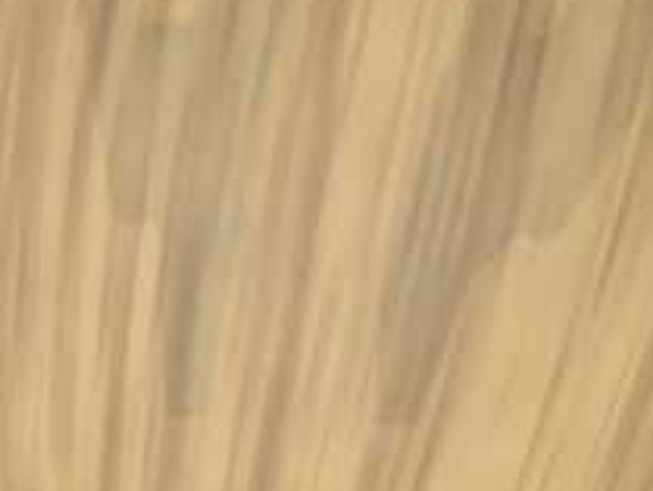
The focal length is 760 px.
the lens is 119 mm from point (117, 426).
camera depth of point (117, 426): 119 mm
